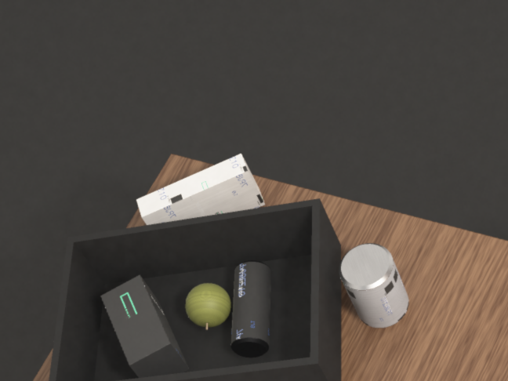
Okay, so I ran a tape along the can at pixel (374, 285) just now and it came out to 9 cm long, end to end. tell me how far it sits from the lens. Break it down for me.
Physical size ≈ 9.0 cm (given)
Endpoints: (357, 245), (390, 325)
Size in pixels = sqrt((390 - 357)^2 + (325 - 245)^2) = 87 px
Focal length ≈ 1330 px
Distance = focal length * physical size / size in pixels = 1330 * 9.0 / 87 = 137.6 cm
